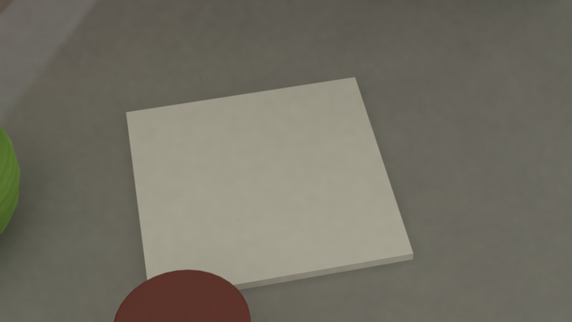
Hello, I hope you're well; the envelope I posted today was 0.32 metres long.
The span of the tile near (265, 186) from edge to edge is 0.11 metres.
